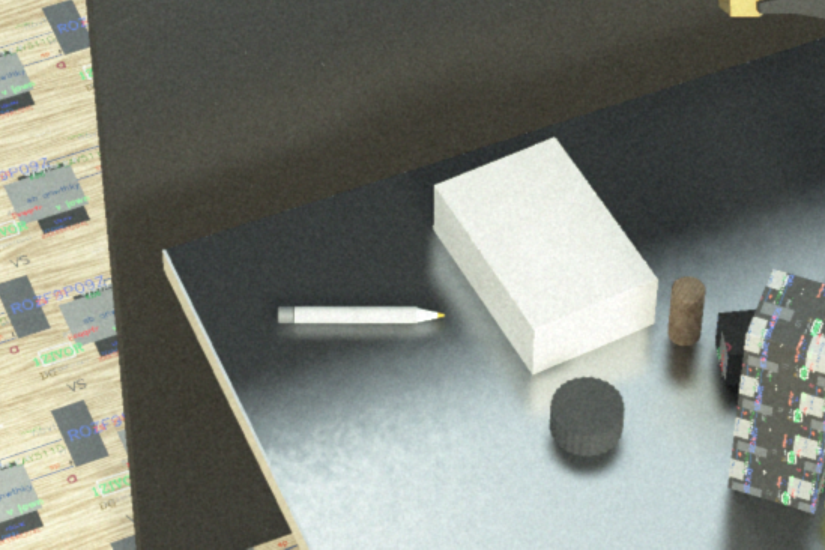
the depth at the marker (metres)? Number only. 3.05
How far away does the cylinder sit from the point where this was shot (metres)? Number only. 3.01
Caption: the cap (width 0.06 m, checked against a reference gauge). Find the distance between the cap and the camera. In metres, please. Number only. 3.06
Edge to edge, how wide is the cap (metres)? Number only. 0.06
